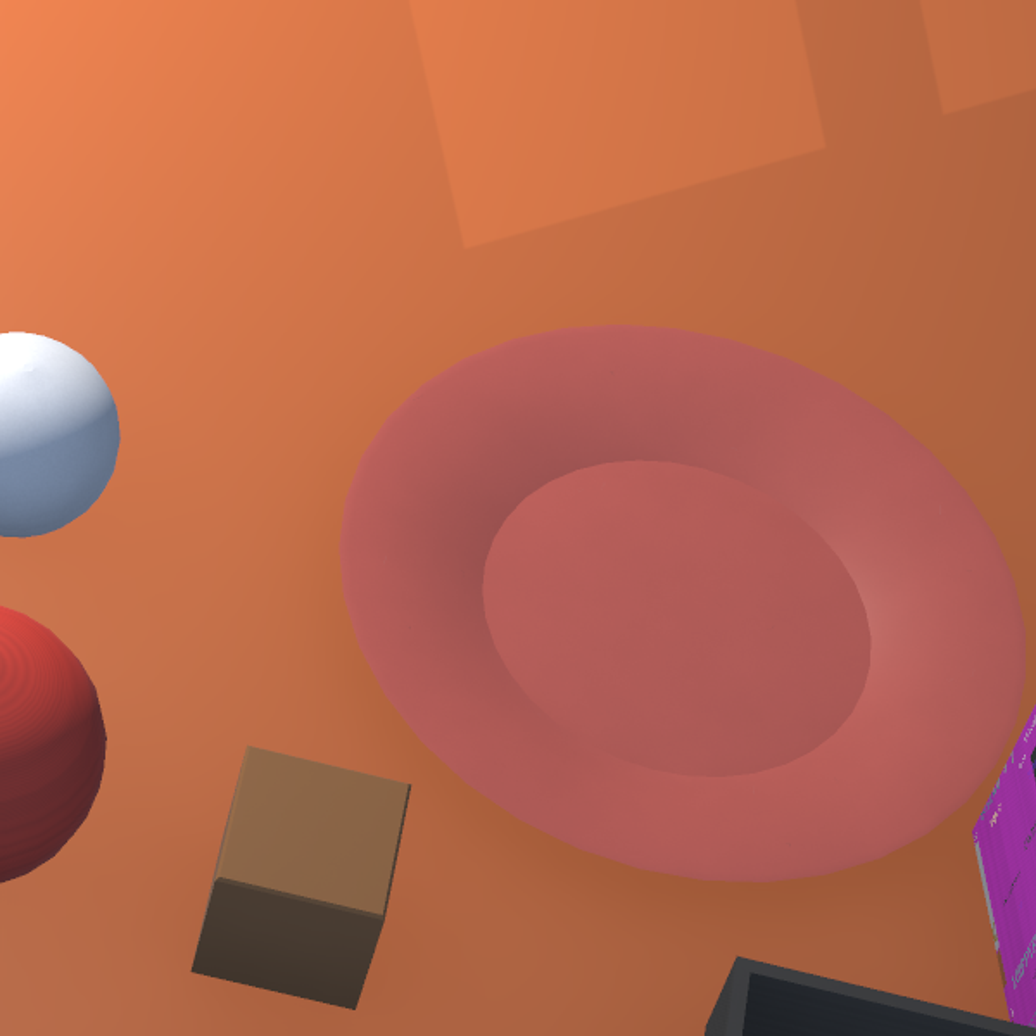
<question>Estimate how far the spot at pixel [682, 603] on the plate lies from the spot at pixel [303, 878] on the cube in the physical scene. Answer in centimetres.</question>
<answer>18.4 cm</answer>
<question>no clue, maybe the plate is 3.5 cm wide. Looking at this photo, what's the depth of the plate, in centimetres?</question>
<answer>117.5 cm</answer>
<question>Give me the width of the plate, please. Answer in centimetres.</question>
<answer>20 cm</answer>
